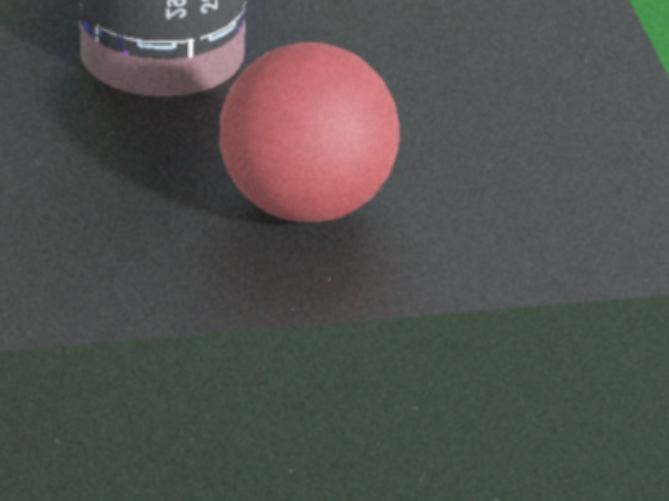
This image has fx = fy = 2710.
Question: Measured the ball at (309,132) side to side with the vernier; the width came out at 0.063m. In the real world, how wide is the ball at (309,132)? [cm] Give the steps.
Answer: Real span ≈ 6.3 cm (given)
Answer: 6.3 cm
